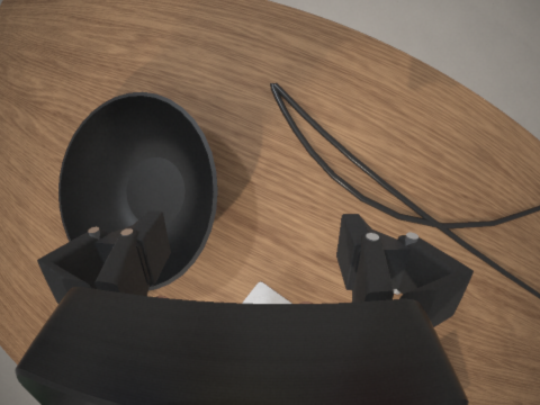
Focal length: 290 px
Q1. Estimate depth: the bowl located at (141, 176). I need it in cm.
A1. 24.9 centimeters

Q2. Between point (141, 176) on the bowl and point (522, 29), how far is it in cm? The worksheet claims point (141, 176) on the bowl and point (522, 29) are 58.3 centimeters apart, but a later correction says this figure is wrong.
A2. 147.5 centimeters

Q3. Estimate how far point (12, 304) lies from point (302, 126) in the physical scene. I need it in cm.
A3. 46.5 centimeters

